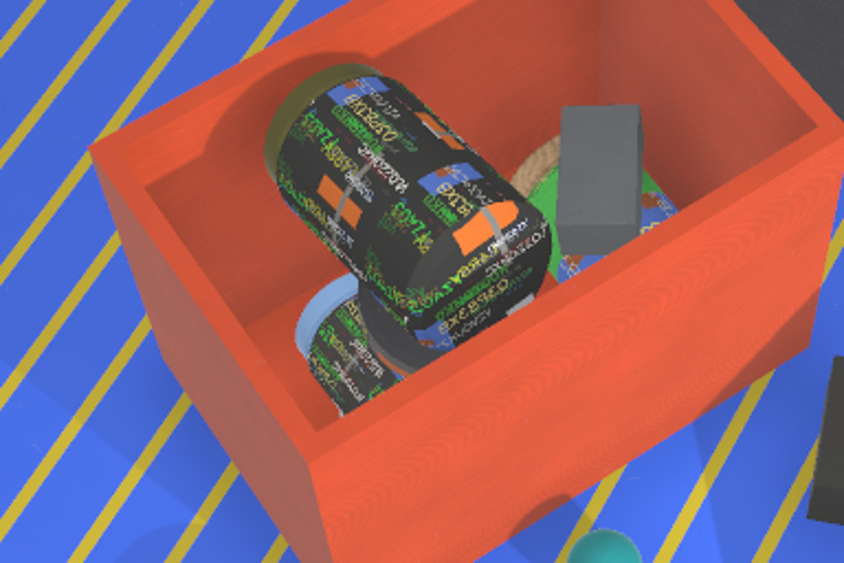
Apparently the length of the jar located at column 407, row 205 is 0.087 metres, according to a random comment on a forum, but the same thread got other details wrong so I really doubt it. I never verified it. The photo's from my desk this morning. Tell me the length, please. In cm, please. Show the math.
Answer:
Distance ≈ 106.6 cm
Opposite edges: (293, 91), (514, 312)
Size in the image = √((514 − 293)² + (312 − 91)²) = 313 px
Focal length ≈ 2220 px
Actual size = distance × size in the image ÷ focal length = 106.6 × 313 ÷ 2220 = 15.0 cm
